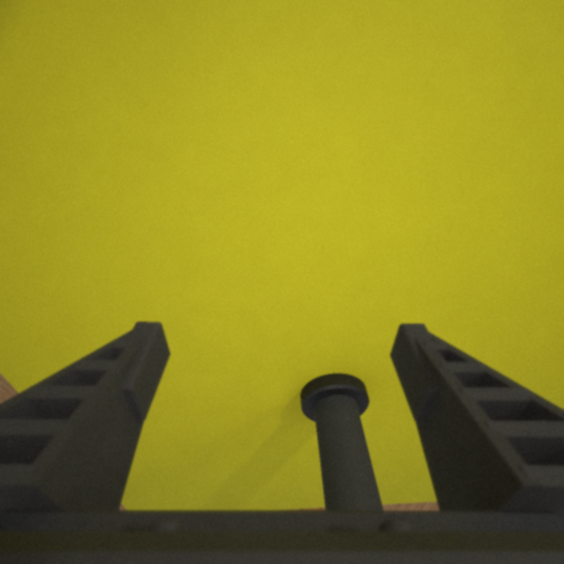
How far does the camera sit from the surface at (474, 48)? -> 20 cm
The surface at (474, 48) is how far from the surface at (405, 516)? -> 26.3 cm
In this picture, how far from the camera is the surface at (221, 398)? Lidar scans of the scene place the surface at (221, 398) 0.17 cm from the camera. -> About 41.6 cm, going by the photo. Is 0.17 cm a typo?
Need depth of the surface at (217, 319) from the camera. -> 33.2 cm
